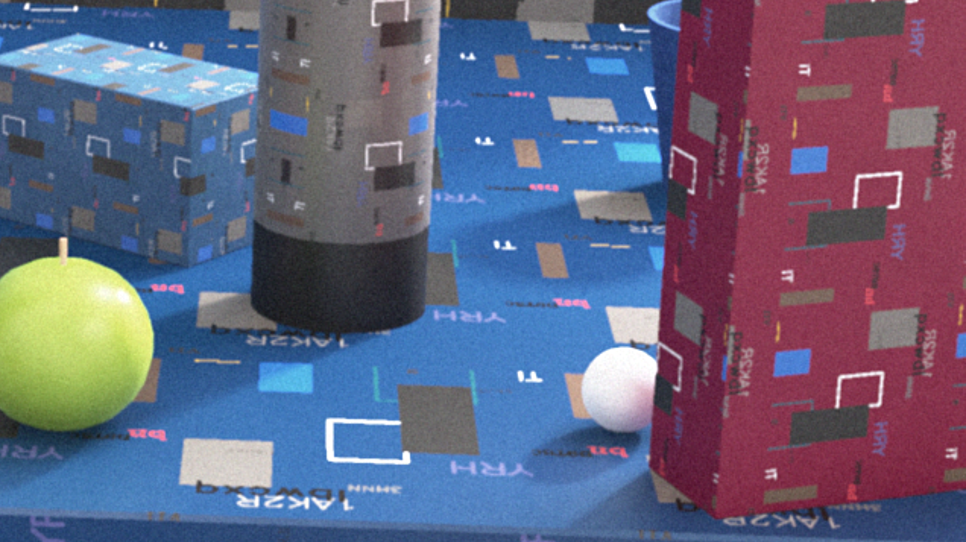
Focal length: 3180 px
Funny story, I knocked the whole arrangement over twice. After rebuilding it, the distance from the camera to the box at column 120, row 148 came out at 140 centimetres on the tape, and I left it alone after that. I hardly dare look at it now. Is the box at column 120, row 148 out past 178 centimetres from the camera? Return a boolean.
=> false
